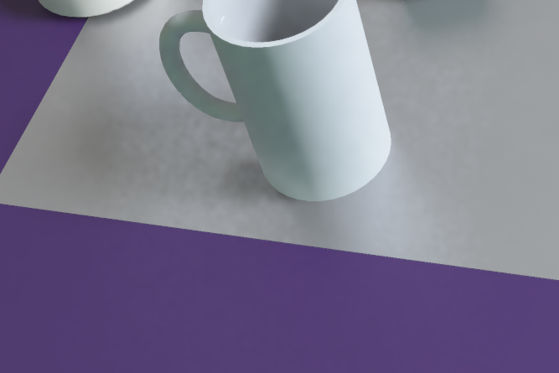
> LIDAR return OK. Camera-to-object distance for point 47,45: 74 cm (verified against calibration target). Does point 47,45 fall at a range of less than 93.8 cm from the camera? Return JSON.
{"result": true}
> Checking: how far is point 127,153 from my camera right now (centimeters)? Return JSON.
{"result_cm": 66.8}
